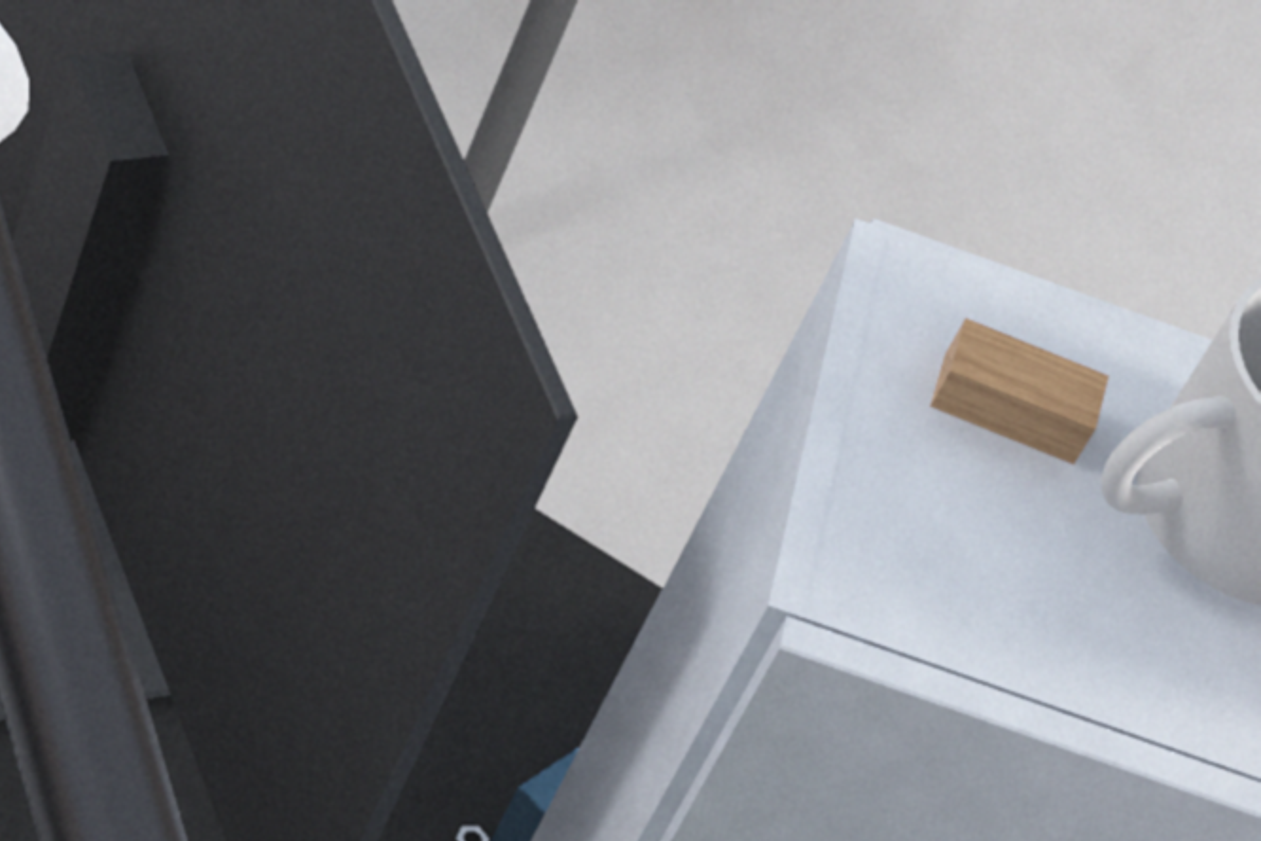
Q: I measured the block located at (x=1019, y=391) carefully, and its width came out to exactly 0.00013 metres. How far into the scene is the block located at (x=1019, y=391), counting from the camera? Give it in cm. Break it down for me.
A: 0.00013 metres can't be right, so I'll go by the picture.
Actual size: about 3.2 cm
Endpoints: (1003, 434), (1037, 348)
Apparent size = sqrt((1037 - 1003)^2 + (434 - 348)^2) = 92 px
Focal length: about 4730 px
Distance from the camera = focal length * actual size / apparent size = 4730 * 3.2 / 92 = 164.5 cm
